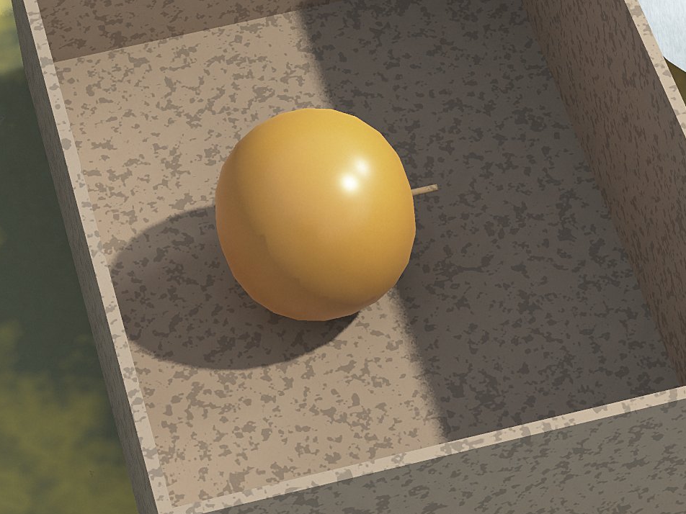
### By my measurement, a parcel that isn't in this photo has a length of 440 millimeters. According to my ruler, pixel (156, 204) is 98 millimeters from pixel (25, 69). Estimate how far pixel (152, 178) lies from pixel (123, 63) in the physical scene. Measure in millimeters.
72 millimetres

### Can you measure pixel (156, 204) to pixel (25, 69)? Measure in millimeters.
98 millimetres

